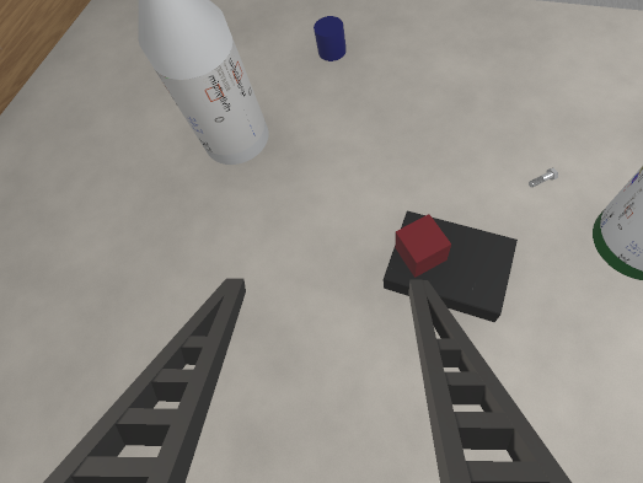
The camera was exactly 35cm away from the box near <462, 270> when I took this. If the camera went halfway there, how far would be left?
17.5cm
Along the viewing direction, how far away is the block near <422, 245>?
approx. 33.1cm
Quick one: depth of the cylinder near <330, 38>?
approx. 48.4cm
